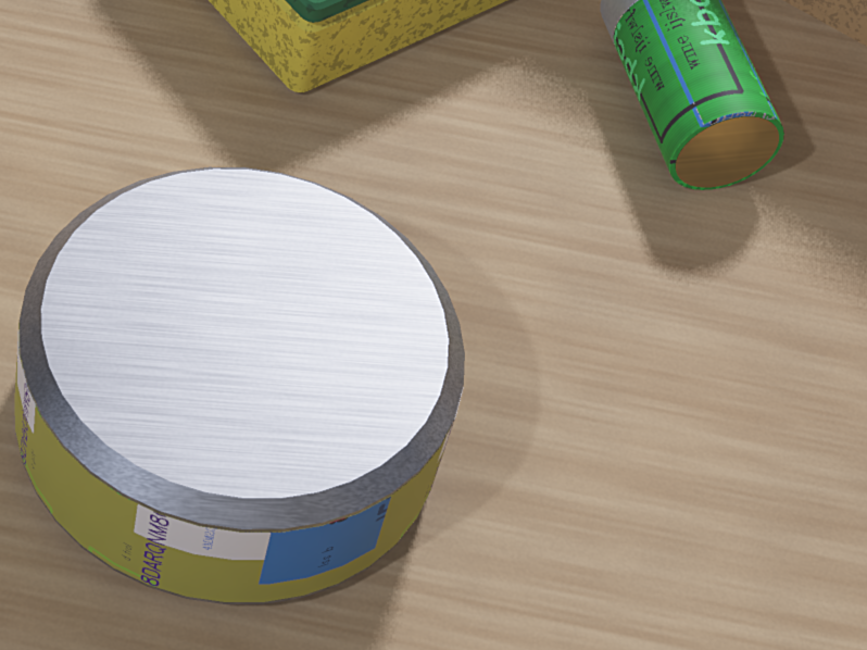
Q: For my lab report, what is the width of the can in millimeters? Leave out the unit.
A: 82
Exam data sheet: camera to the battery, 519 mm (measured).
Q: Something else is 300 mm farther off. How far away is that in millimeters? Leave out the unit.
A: 819
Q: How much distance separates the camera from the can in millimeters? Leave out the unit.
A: 436
